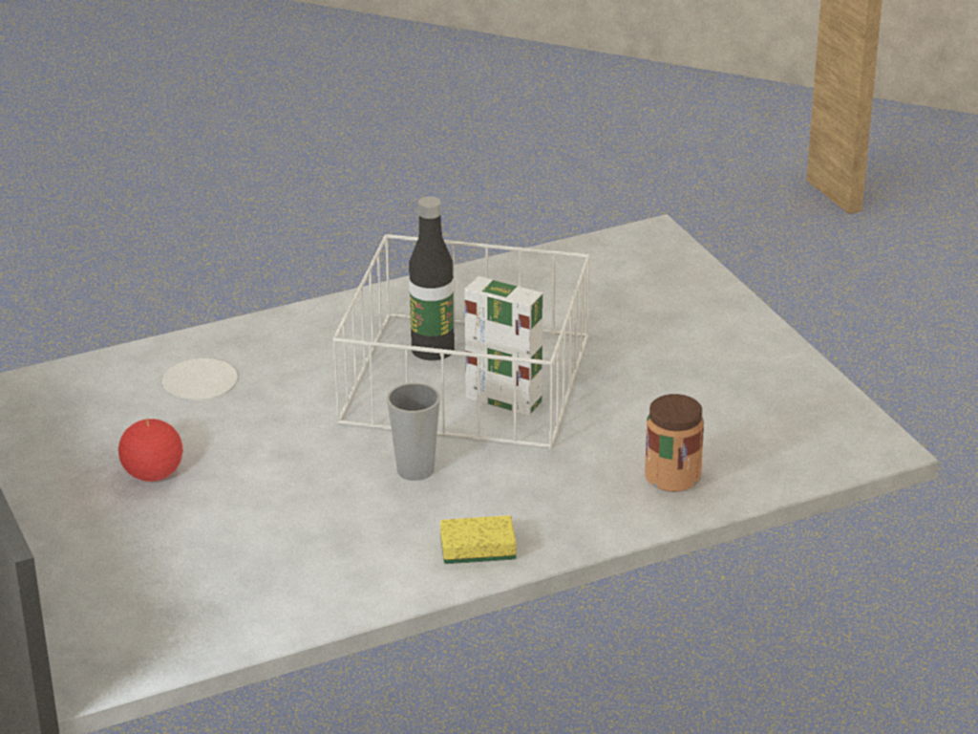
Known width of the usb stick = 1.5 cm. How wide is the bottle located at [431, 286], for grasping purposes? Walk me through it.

Distance ≈ 299.6 cm
Edges: (409, 274), (453, 273)
Size in the image = √((453 - 409)² + (274 - 273)²) = 44 px
Focal length ≈ 2230 px
Real size = distance × size in the image / focal length = 299.6 × 44 / 2230 = 5.9 cm
